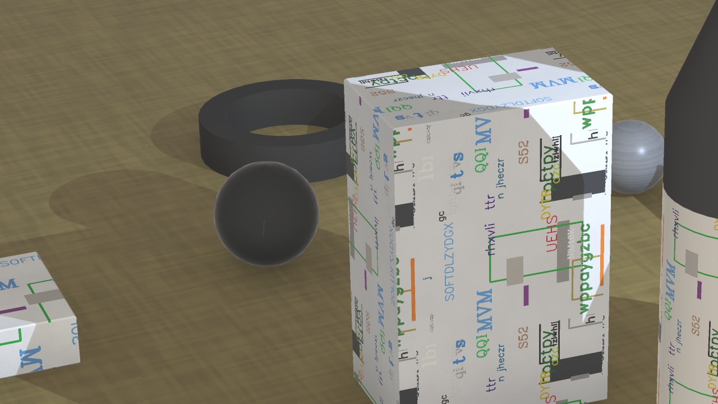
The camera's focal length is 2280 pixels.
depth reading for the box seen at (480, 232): 1030 mm
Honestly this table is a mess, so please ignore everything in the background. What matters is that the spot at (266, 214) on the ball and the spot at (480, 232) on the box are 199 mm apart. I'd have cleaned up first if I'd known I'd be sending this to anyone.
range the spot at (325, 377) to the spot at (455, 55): 451 mm
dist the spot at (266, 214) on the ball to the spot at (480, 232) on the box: 199 mm
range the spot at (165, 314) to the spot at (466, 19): 474 mm
